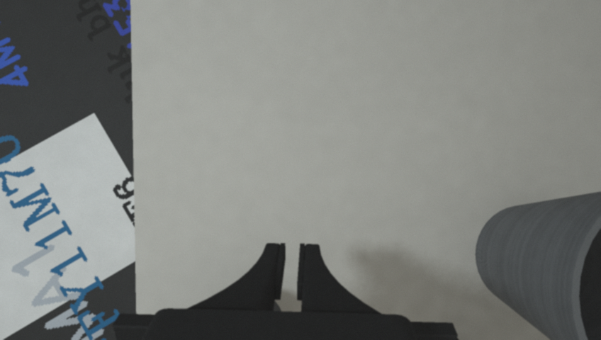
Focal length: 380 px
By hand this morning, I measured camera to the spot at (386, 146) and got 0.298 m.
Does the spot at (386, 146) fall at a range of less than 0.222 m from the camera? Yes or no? No.
